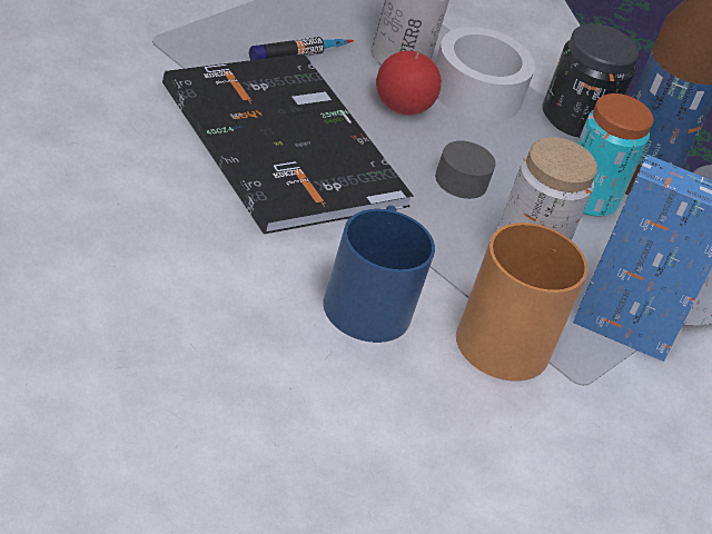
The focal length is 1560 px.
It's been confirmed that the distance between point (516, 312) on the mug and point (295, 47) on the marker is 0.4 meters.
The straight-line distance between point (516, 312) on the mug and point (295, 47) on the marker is 0.4 meters.
